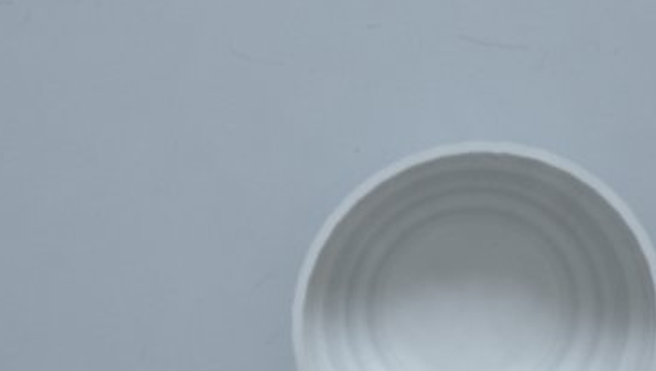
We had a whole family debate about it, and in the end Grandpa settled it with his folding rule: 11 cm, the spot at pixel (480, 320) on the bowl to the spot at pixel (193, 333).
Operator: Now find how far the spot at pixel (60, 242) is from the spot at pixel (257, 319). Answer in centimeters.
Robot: 7.9 cm
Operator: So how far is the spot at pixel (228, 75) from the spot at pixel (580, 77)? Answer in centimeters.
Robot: 12.4 cm
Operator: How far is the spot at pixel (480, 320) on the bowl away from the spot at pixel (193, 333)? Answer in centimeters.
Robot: 11 cm
